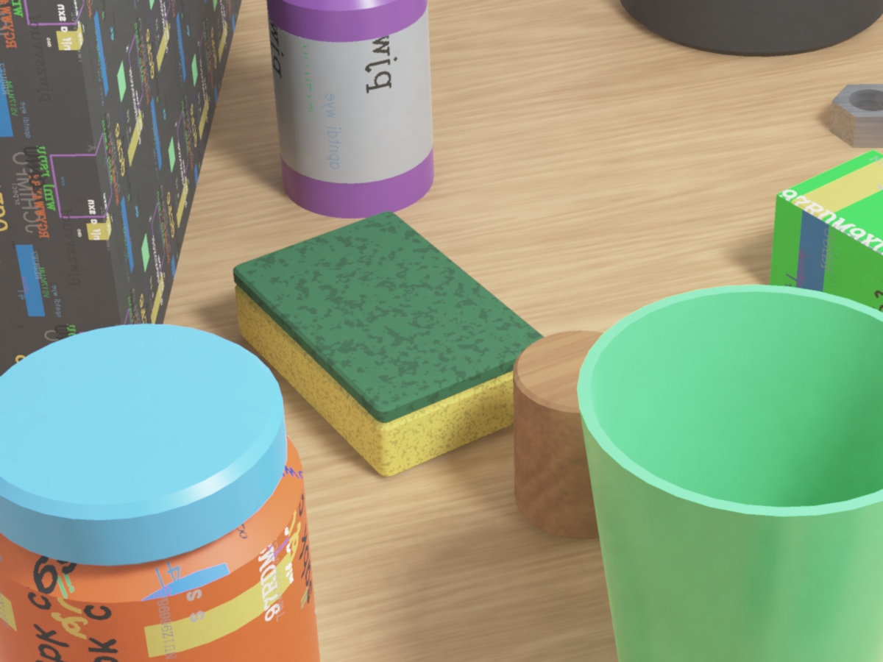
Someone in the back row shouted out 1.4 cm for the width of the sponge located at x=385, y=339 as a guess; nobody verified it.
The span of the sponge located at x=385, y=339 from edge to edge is 6.7 cm.
